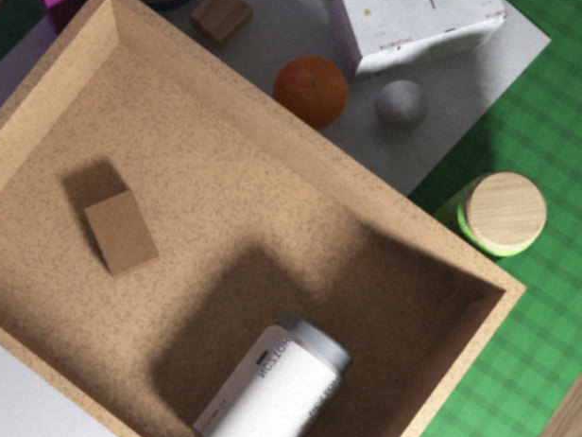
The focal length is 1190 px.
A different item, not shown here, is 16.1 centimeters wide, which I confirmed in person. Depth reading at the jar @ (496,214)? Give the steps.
True span ≈ 6.2 cm
Edge pixels: (465, 186), (534, 237)
Span in pixels = √((534 − 465)² + (237 − 186)²) = 86 px
Distance = focal length × true span / span in pixels = 1190 × 6.2 / 86 = 85.8 cm
